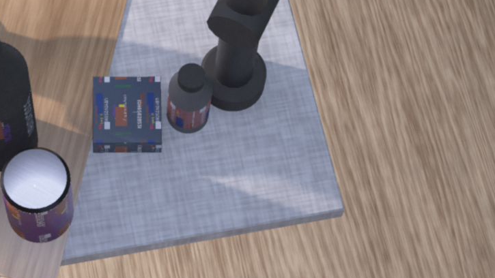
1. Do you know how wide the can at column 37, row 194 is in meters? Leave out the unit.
0.07
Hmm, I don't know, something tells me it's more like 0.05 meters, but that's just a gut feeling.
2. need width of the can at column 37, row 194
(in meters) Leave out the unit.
0.07
